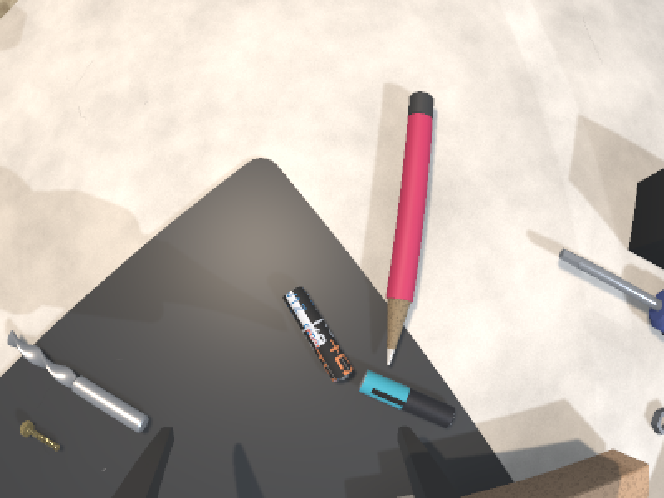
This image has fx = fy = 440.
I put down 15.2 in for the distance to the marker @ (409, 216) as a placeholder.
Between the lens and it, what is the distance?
7.6 in
